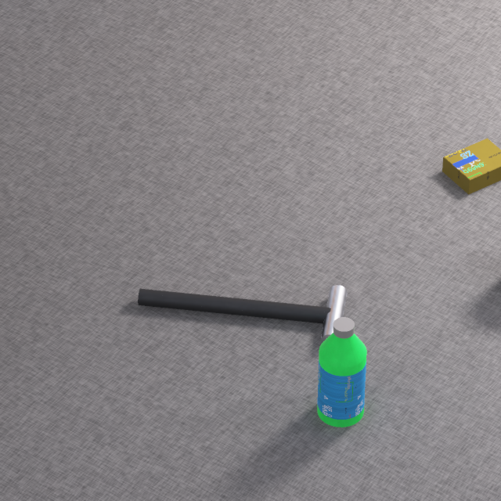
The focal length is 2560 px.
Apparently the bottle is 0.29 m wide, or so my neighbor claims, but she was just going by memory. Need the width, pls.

roughly 0.06 m

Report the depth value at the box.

Depth: 4.05 m.

